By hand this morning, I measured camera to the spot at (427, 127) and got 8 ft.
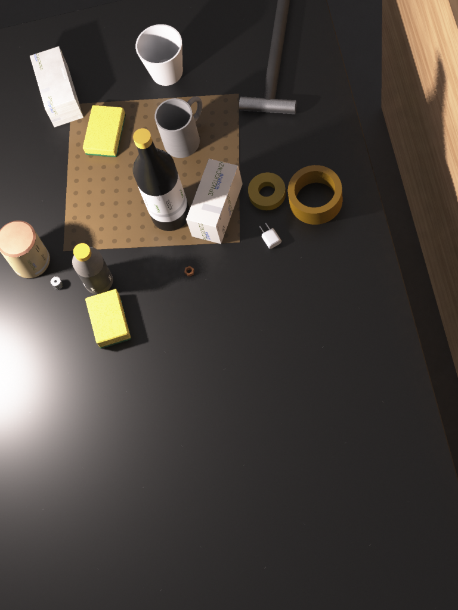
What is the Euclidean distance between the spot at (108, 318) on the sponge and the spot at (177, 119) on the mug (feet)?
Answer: Around 1.4 ft.
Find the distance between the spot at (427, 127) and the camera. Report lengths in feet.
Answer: 8 ft.
